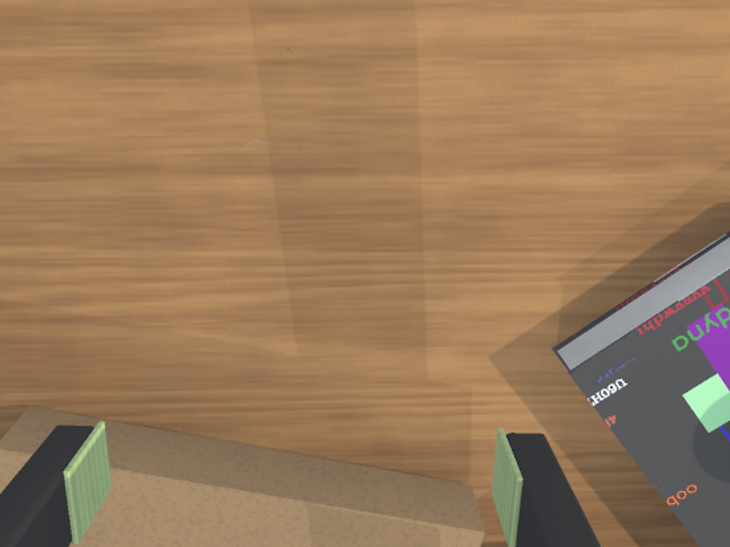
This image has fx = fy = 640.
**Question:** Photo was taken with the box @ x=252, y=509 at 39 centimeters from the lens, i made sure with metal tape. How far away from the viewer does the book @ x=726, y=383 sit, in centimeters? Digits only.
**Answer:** 39

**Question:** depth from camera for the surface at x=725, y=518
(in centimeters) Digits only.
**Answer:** 42.4

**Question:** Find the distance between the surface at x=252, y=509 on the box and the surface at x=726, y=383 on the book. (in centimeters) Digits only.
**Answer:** 29.7

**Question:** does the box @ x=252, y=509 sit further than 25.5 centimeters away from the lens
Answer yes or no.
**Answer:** Yes

